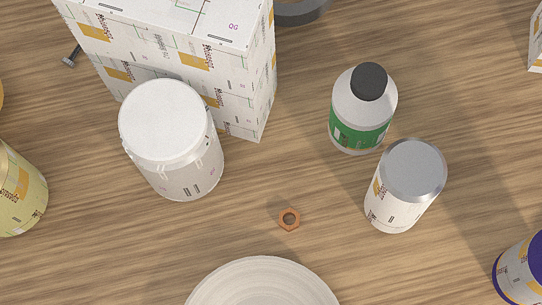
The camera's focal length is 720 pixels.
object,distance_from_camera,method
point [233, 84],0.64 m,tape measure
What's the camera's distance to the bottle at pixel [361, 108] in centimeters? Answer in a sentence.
That's 67.6 cm.
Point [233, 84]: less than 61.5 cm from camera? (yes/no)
no
